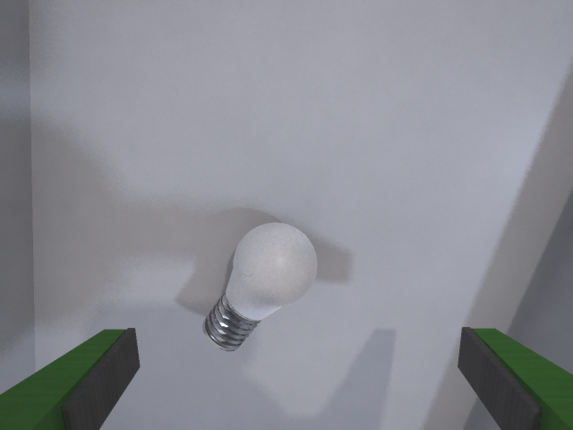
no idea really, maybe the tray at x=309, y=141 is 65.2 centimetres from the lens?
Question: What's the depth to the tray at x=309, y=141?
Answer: 12.3 centimetres.

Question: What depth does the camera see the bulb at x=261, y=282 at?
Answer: 10.8 centimetres.

